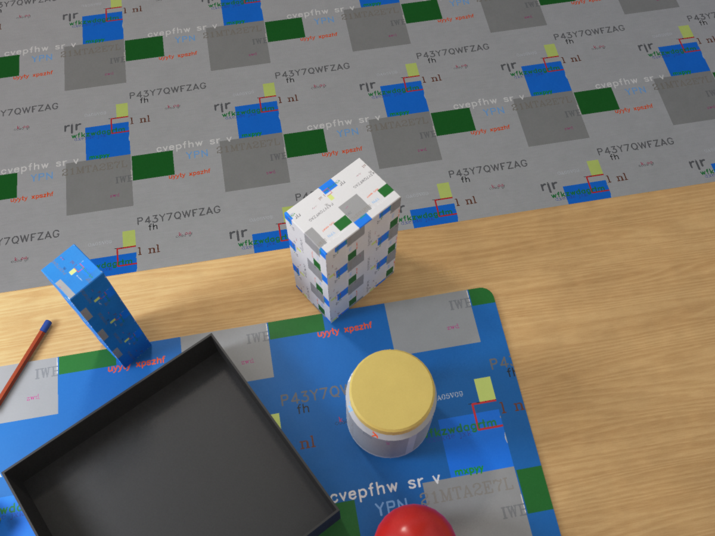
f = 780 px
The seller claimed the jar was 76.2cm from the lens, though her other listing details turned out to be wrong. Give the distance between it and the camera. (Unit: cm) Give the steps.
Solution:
Actual size ≈ 8.5 cm
Opposite edges: (346, 403), (435, 403)
Apparent size = 435 - 346 = 89 px
Depth = focal length × actual size / apparent size = 780 × 8.5 / 89 = 74.5 cm
